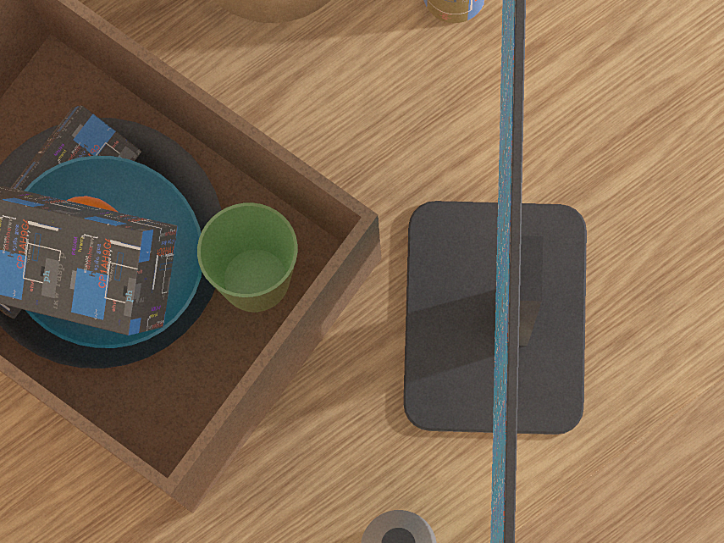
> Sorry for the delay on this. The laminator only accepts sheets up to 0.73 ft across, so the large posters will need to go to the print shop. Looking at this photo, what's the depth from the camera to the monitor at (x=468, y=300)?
Approx. 7.6 ft
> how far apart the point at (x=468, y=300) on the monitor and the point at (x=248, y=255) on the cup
Approx. 0.7 ft
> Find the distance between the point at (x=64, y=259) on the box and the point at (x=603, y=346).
Approx. 1.8 ft
